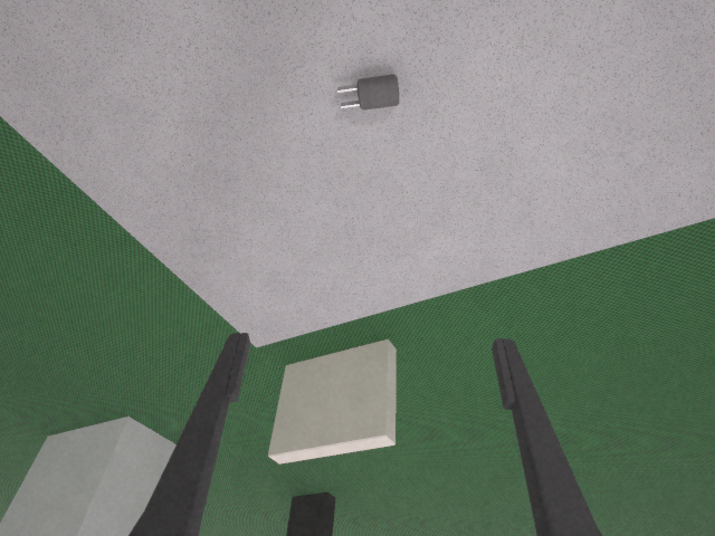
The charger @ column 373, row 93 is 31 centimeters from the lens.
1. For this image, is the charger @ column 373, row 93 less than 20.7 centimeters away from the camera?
Nope.
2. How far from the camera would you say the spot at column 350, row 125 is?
The spot at column 350, row 125 is at a depth of 34.6 centimeters.
